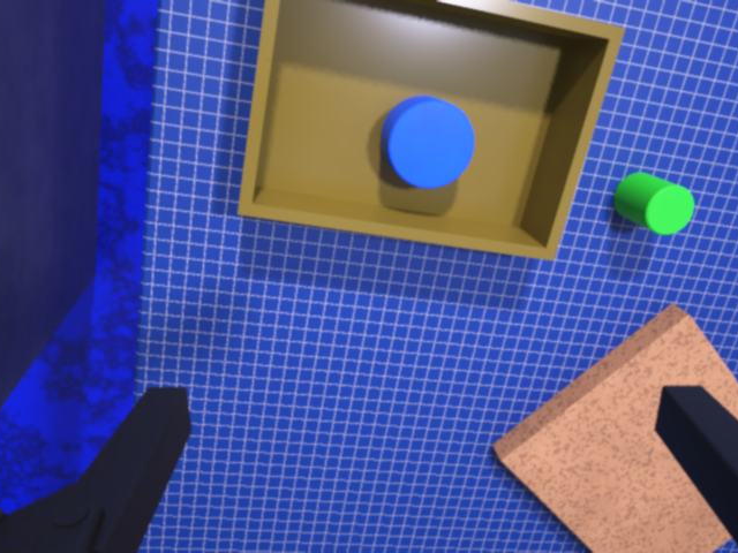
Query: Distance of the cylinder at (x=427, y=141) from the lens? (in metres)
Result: about 0.351m
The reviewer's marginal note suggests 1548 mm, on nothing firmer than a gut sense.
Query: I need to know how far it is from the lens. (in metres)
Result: about 0.351m
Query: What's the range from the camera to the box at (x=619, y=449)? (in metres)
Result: about 0.465m
